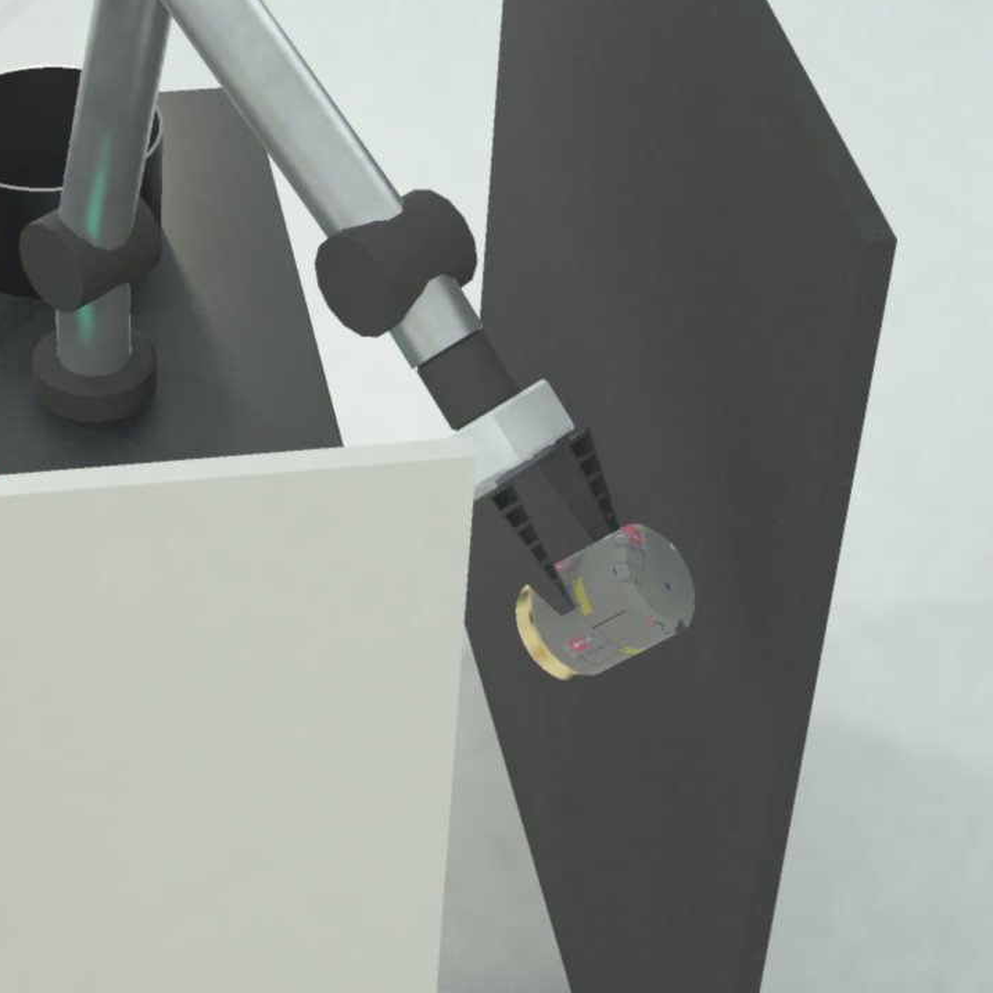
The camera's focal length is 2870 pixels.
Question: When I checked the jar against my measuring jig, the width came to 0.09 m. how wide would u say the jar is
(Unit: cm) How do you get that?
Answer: Physical size ≈ 9.0 cm (given)
No estimate is needed, so the answer is 9.0 cm.
